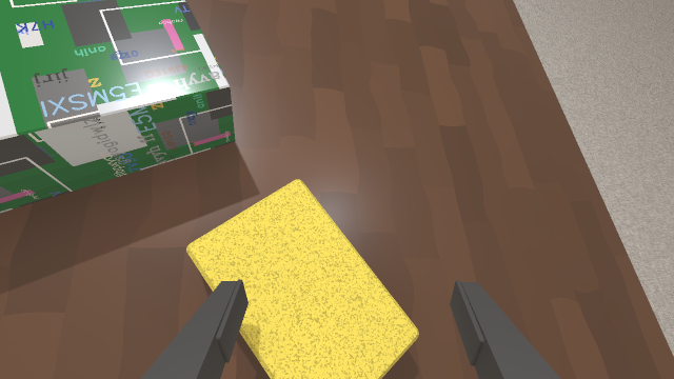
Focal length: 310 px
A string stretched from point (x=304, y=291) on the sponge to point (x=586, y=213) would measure 10.7 inches.
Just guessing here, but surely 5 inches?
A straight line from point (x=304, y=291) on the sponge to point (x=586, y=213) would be 10.7 inches long.
